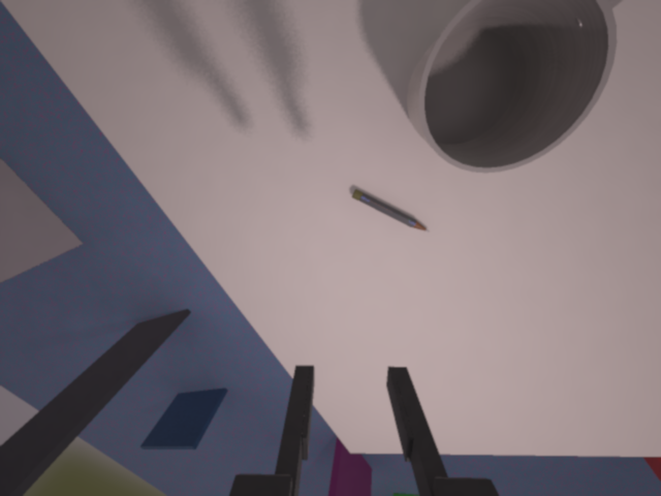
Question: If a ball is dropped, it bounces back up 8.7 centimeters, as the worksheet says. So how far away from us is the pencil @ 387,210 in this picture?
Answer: ~27.2 centimeters

